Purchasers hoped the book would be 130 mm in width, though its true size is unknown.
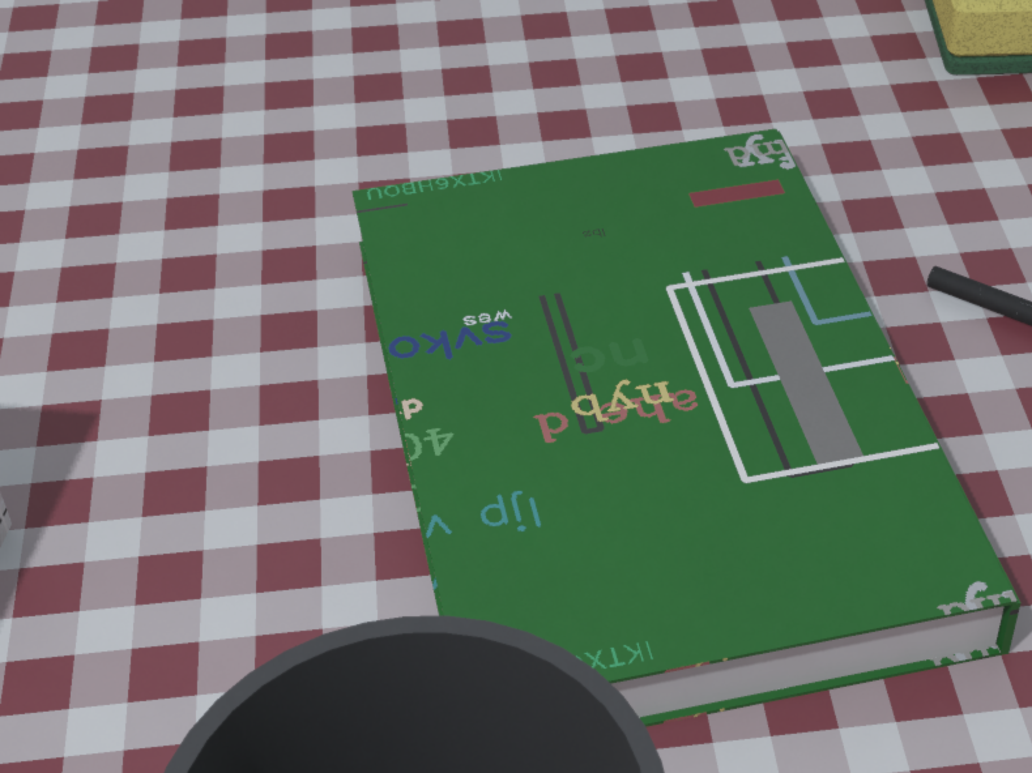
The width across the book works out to 117 mm.
